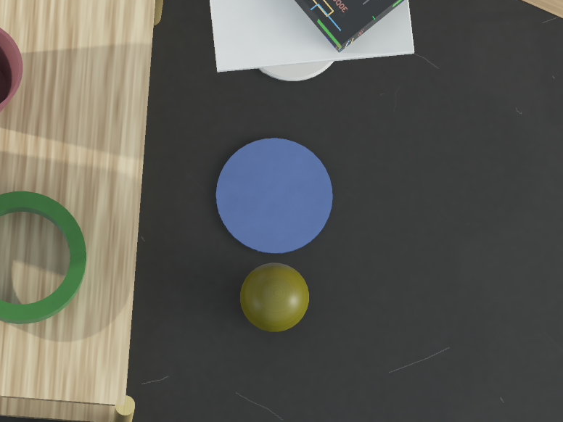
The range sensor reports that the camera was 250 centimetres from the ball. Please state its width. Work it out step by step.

Depth = 250.0 cm, as given
Edges: (243, 282), (304, 312)
Size in pixels = sqrt((304 - 243)**2 + (312 - 282)**2) = 68 px
Focal length ~ 3200 px
Real size = depth * size in pixels / focal length = 250.0 * 68 / 3200 = 5.3 cm
